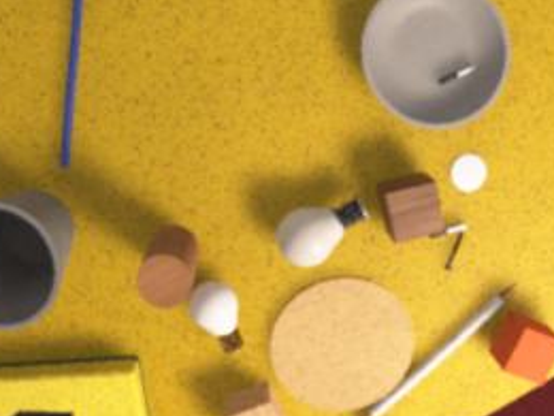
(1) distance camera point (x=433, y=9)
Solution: The depth is 0.398 m.
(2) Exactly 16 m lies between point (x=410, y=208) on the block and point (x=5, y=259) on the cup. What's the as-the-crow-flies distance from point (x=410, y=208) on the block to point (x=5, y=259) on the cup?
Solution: That 16 m doesn't fit this picture. I'd estimate 0.241 m.
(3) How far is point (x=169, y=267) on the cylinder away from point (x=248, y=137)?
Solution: Roughly 0.095 m.
